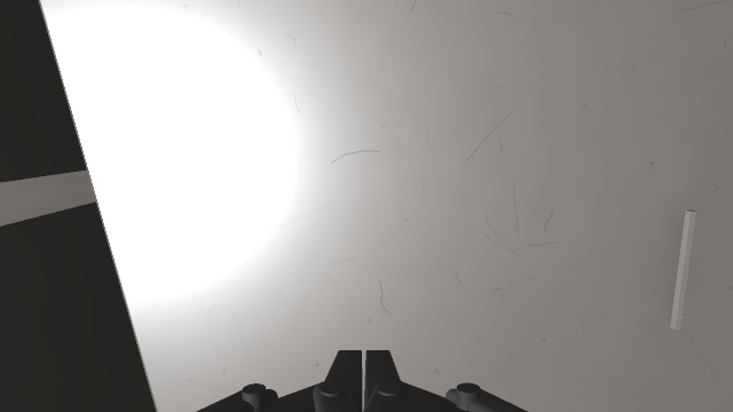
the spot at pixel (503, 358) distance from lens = 11 in
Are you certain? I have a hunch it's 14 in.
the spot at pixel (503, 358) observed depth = 11 in
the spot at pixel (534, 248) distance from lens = 10 in
